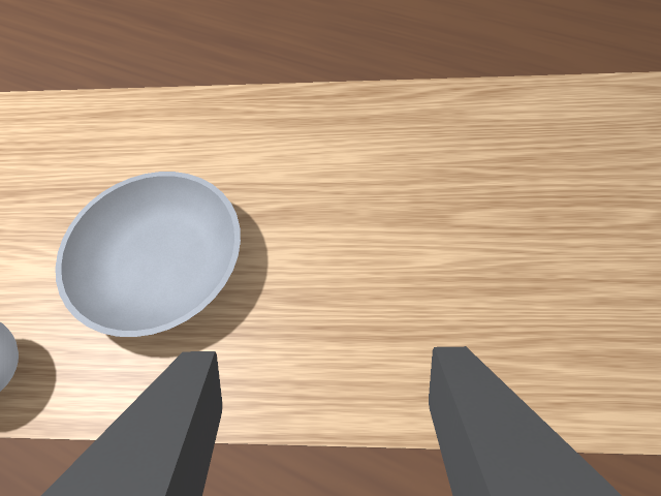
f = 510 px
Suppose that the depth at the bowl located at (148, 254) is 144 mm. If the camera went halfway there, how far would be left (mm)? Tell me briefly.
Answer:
Going by the figure you gave, it's 72 mm.
